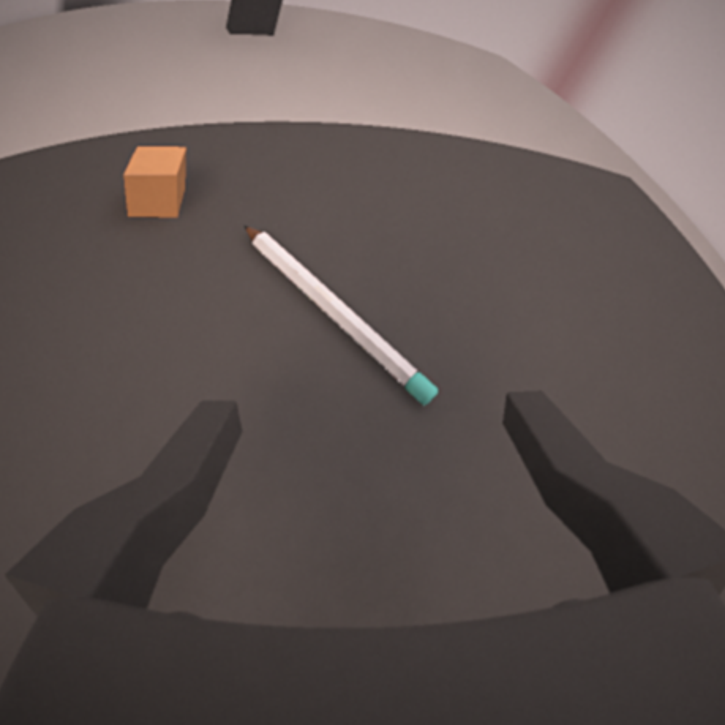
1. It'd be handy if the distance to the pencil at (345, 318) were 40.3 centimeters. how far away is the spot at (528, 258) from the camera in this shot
The distance between the lens and the spot at (528, 258) is 24.6 centimeters.
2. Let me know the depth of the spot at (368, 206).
Relative to the camera, the spot at (368, 206) sits at a depth of 22.4 centimeters.
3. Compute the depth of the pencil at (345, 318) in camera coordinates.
The pencil at (345, 318) sits 16.5 centimeters from the camera.
